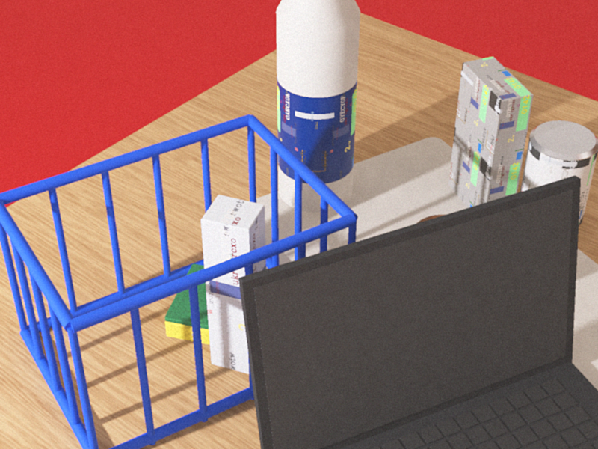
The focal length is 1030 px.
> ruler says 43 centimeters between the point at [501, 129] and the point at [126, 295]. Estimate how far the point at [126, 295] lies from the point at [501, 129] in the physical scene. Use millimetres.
430 mm
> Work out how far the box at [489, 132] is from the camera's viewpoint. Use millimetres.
roughly 1104 mm
